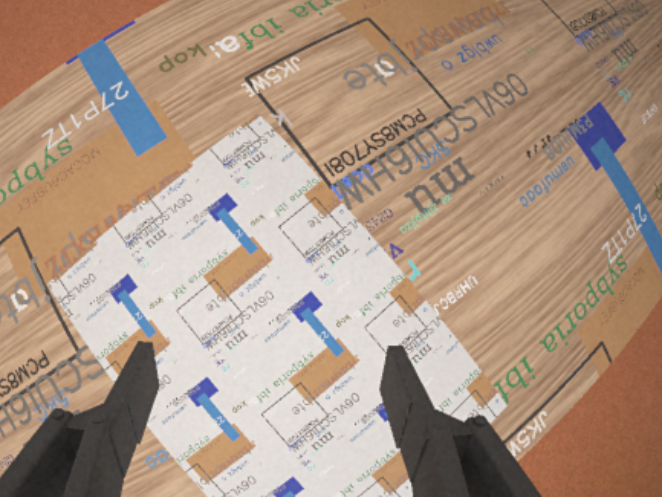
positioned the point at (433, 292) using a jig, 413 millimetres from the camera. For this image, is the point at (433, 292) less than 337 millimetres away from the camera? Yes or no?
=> no
